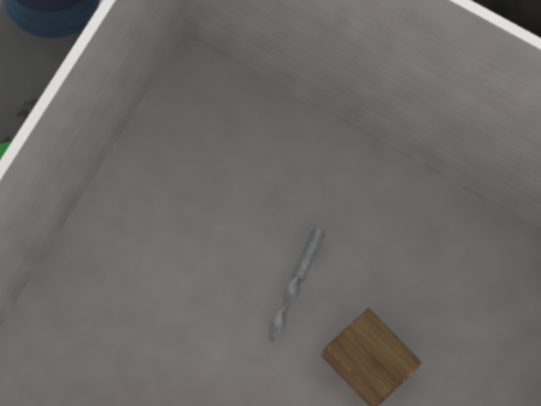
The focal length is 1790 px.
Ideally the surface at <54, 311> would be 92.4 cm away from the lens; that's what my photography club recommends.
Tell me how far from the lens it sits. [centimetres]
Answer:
Around 102.5 cm.
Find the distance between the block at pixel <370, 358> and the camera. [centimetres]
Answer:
Around 100.6 cm.
